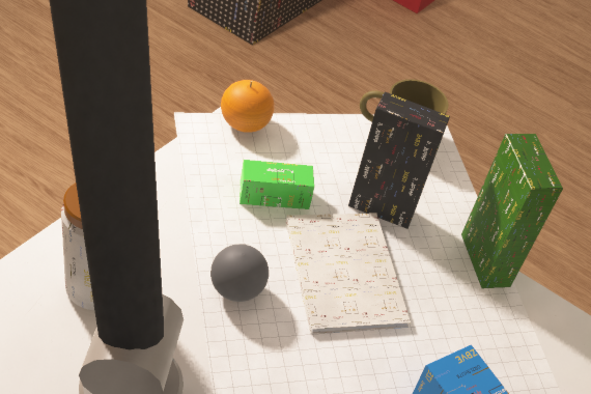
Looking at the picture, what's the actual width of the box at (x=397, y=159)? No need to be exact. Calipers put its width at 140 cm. I think there's been a mix-up: it looks like 8 cm, not 140 cm.
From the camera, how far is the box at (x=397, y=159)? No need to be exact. 108 cm
